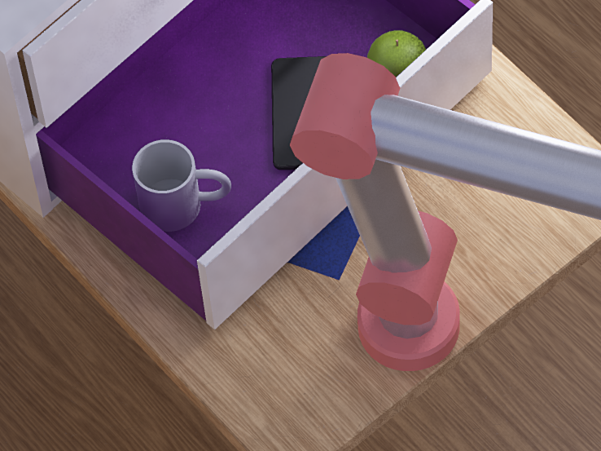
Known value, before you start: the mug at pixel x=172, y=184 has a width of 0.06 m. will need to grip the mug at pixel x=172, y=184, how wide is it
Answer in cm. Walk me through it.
Actual span = 6.0 cm (from the question)
Answer: 6.0 cm
